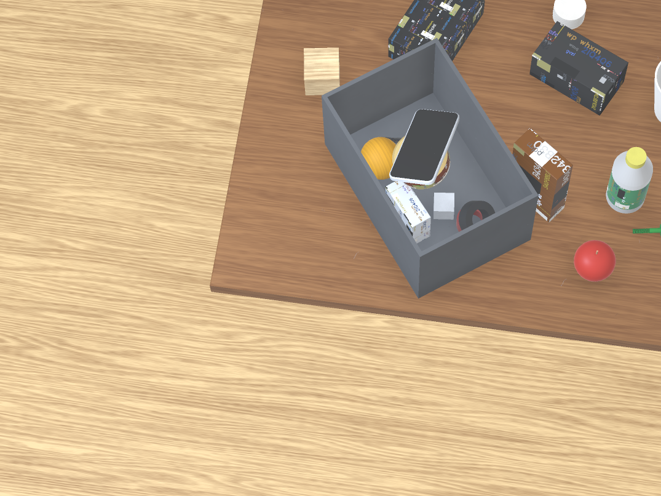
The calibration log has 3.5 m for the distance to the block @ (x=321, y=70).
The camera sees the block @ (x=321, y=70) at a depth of 3.5 m.
